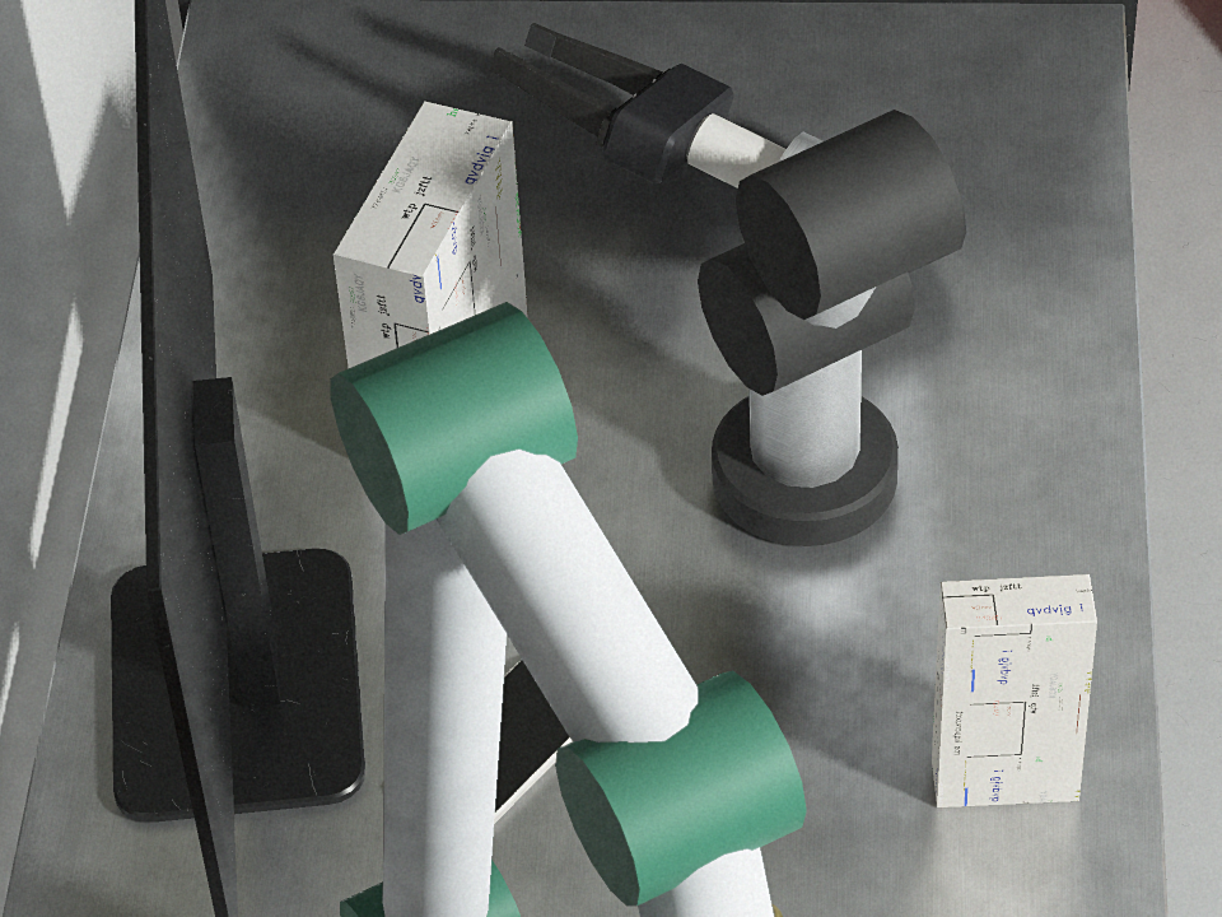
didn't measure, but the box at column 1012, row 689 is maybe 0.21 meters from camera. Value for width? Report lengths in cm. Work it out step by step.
Distance from the camera ≈ 227.8 cm
Opposite edges: (936, 687), (1089, 694)
Span in the image = √((1089 − 936)² + (694 − 687)²) = 153 px
Focal length ≈ 3610 px
Real span = distance from the camera × span in the image ÷ focal length = 227.8 × 153 ÷ 3610 = 9.7 cm
